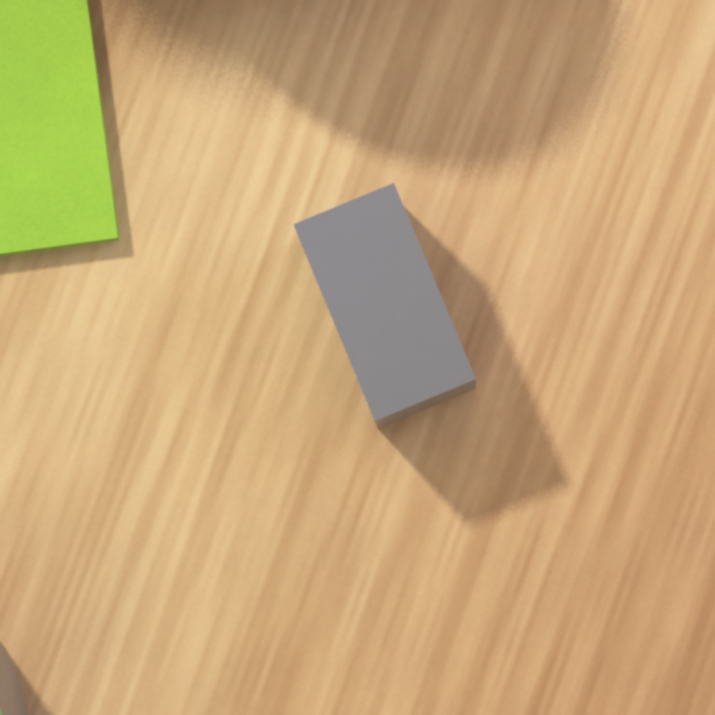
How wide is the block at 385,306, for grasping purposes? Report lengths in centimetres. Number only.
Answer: 2.1
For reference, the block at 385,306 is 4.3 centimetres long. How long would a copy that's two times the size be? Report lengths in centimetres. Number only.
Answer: 8.6
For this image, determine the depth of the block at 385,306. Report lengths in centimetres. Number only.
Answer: 68.1
